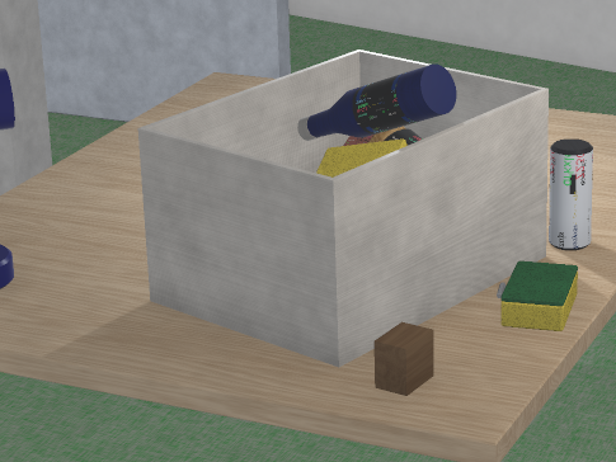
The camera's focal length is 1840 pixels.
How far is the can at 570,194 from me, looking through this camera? 2.29 m
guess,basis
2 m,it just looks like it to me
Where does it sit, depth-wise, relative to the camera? 2.29 m
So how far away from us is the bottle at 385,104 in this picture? 2.16 m
